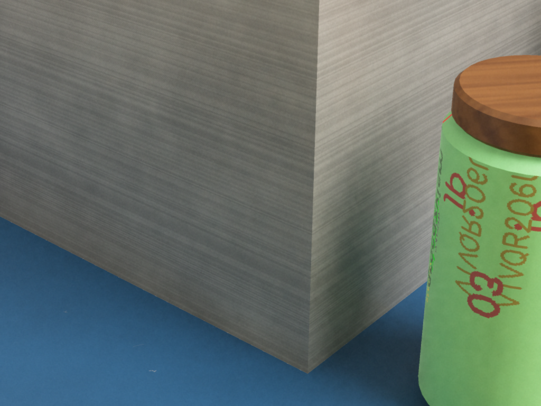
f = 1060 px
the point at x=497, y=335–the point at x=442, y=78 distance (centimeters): 14
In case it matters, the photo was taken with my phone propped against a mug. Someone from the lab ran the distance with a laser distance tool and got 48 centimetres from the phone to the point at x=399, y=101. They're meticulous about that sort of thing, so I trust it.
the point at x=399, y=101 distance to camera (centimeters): 48
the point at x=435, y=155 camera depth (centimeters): 53
